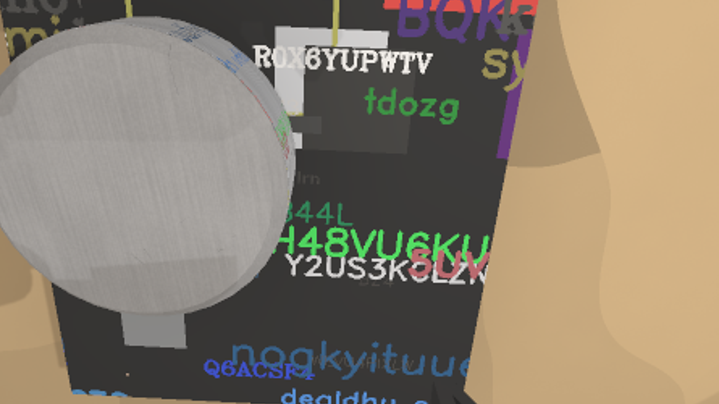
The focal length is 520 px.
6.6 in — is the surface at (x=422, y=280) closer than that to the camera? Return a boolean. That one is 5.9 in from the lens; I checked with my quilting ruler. true
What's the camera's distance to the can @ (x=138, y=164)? 4.1 in
